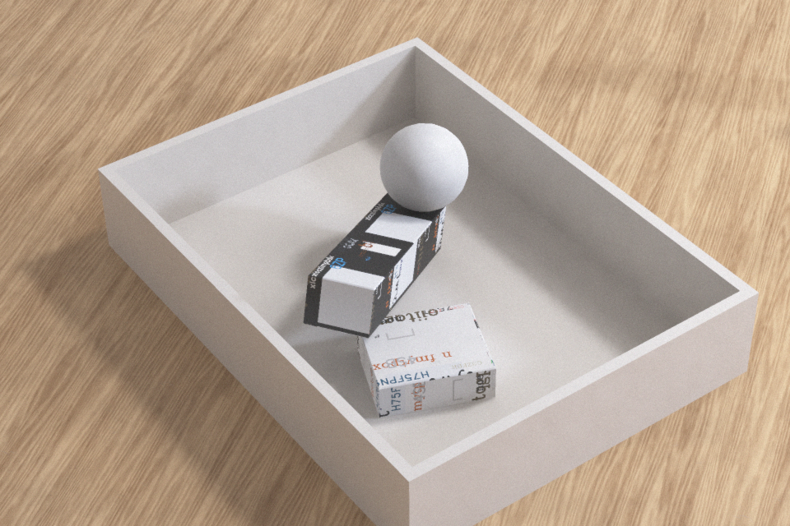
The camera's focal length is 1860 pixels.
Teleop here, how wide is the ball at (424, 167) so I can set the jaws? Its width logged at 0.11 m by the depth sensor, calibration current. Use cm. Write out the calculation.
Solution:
Physical size = 11.0 cm, as given
Answer: 11.0 cm
